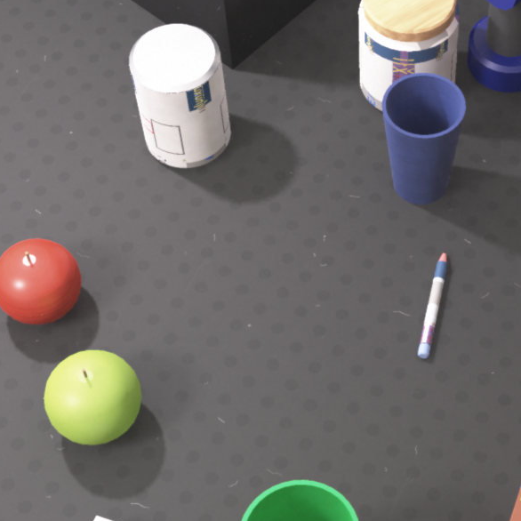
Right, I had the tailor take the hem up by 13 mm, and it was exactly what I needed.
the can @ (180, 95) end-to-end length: 126 mm.
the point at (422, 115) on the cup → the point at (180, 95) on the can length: 201 mm.
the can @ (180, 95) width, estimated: 72 mm.
